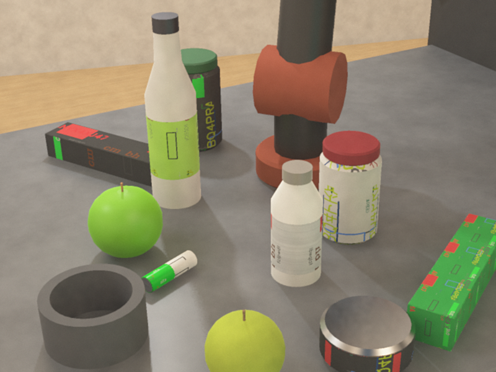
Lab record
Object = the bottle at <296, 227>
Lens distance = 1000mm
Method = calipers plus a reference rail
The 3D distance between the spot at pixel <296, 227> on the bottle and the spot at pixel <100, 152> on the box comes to 462mm.
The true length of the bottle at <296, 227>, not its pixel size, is 169mm.
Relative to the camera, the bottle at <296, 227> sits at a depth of 1000mm.
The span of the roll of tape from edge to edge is 120mm.
